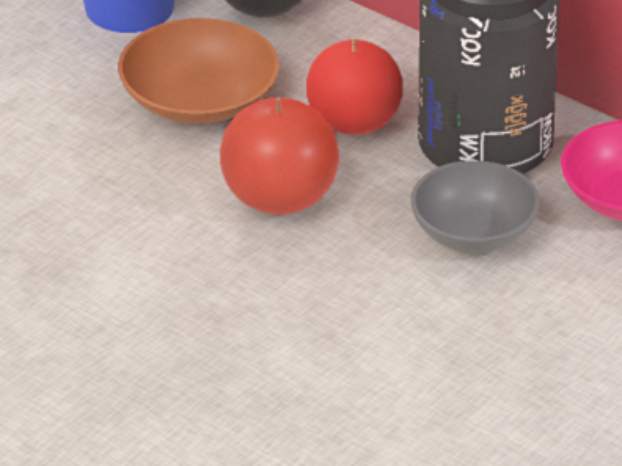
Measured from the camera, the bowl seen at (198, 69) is 9 ft away.
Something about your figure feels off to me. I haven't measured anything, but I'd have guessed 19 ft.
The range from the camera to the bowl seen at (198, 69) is 9 ft.
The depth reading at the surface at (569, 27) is 9 ft.
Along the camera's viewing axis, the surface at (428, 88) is 8 ft out.
